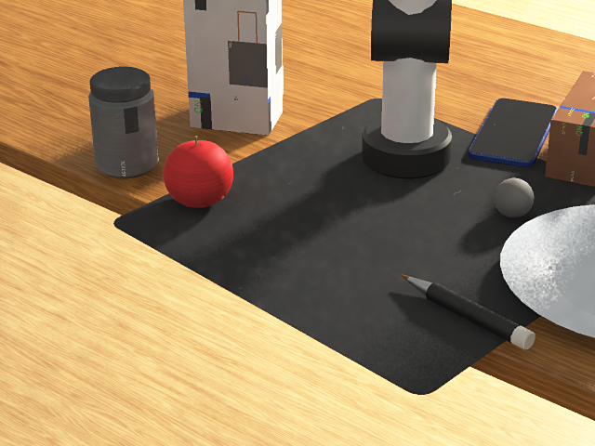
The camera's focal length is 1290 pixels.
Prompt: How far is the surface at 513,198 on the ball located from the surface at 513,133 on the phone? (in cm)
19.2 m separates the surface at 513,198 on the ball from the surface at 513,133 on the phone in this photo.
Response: About 19.2cm, going by the photo. Is 19.2 m a typo?

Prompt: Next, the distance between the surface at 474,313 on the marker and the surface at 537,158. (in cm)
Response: approximately 34.1cm

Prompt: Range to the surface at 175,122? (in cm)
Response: approximately 152.8cm

